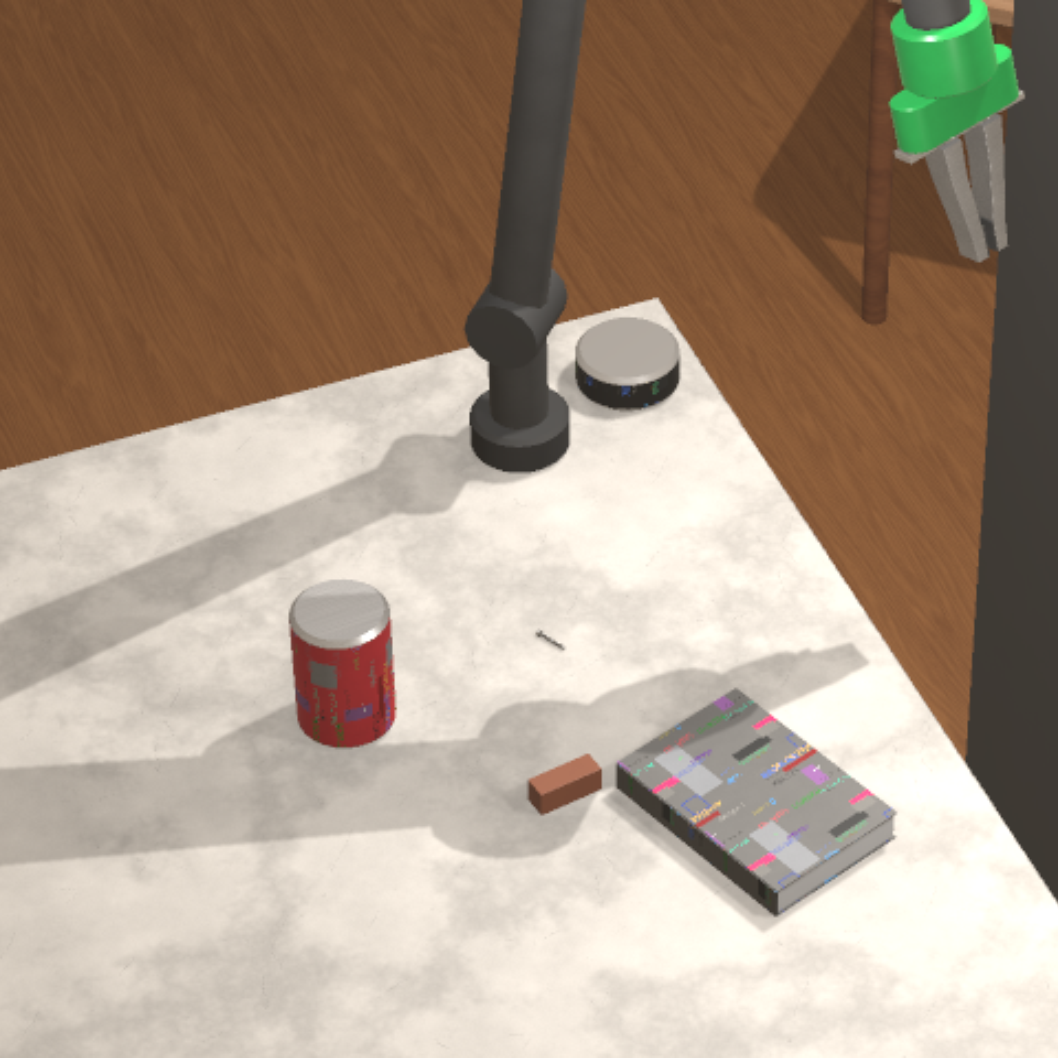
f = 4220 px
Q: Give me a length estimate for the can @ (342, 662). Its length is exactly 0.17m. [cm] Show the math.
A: True size = 17.0 cm (given)
There's nothing to calculate: the length is 17.0 cm.
